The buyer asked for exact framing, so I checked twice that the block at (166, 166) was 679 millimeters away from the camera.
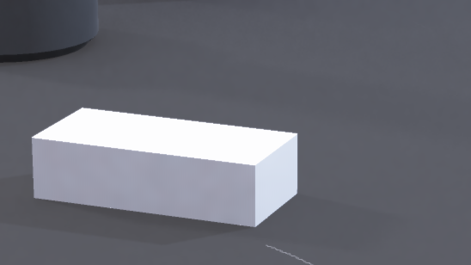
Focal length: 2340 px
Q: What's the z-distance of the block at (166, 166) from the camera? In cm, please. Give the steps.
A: Distance = 67.9 cm, as given
Answer: 67.9 cm
